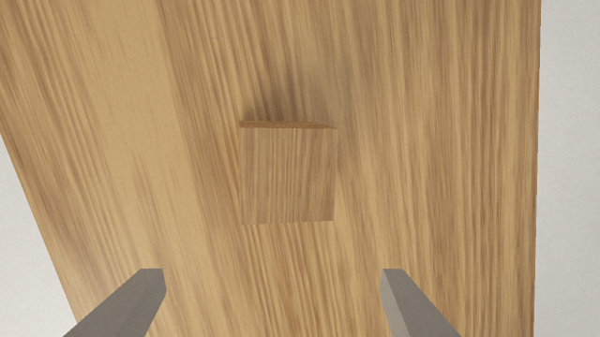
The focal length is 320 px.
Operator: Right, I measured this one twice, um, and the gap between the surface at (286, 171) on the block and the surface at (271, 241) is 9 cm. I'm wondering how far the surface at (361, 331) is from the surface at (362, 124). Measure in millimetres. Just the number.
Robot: 188
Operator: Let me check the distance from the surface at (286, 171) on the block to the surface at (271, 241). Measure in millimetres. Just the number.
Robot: 90
